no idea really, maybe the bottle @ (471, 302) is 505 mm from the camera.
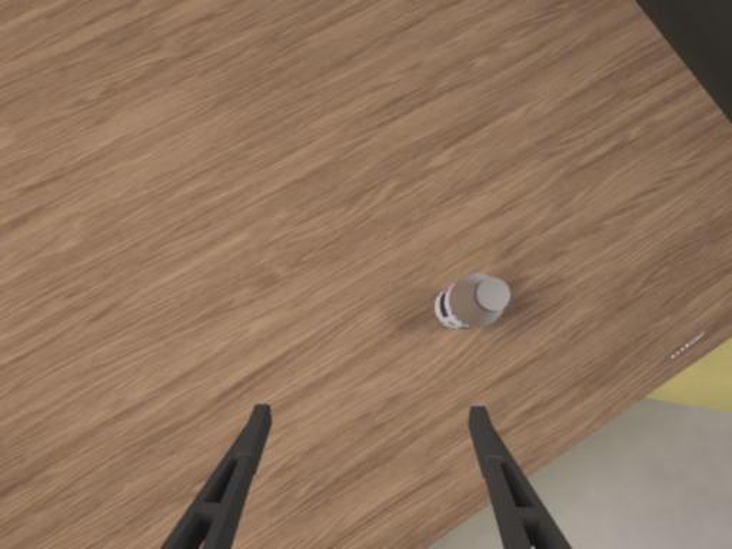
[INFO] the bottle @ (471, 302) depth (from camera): 397 mm
